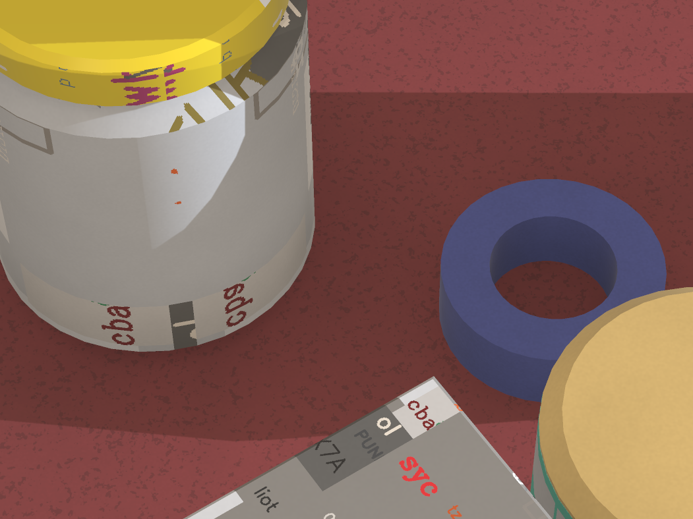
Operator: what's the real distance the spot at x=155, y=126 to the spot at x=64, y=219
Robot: 1.6 inches or so.
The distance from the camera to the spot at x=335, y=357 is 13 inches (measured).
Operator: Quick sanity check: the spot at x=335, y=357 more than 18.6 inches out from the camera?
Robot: Nope
